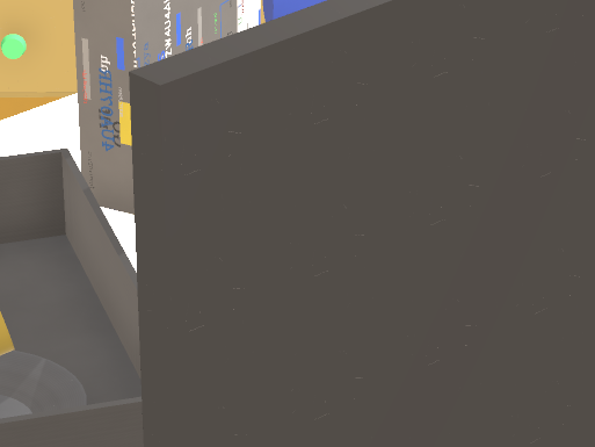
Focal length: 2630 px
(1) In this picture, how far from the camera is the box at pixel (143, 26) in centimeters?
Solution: 205 centimetres
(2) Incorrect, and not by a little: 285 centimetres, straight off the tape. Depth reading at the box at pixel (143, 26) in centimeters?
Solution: 285 centimetres
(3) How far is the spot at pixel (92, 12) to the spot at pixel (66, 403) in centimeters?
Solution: 53 centimetres
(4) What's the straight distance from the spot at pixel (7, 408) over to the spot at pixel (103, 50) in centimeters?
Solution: 50 centimetres
